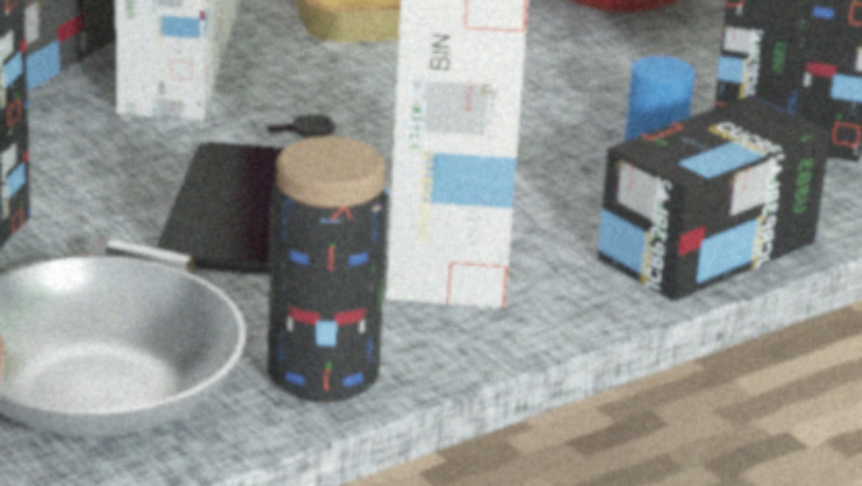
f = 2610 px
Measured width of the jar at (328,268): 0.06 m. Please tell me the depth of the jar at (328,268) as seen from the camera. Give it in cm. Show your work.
Actual span ≈ 6.0 cm, as given
Opposite edges: (270, 267), (383, 272)
Span in pixels = √((383 - 270)² + (272 - 267)²) = 113 px
Depth = focal length × actual span / span in pixels = 2610 × 6.0 / 113 = 138.6 cm
